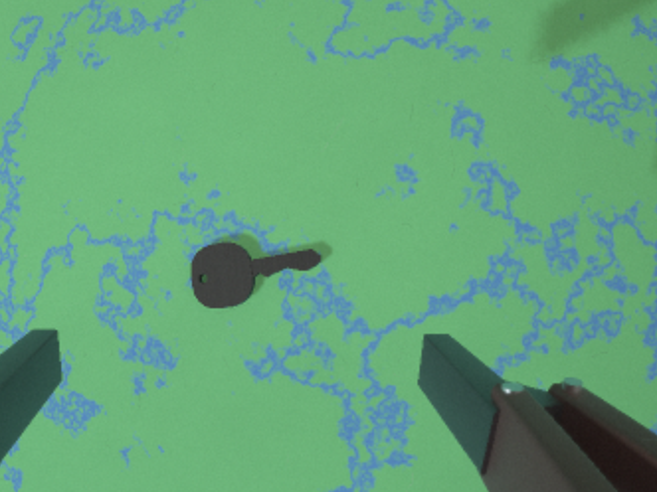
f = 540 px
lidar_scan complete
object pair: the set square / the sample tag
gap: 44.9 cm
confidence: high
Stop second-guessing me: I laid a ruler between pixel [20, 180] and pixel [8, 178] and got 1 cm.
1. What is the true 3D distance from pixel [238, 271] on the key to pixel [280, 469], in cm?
8.8 centimetres.
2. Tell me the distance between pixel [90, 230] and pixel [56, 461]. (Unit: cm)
12.4 centimetres.
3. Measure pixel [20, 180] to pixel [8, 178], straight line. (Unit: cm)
1 centimetre.
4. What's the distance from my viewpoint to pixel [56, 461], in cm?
24 centimetres.
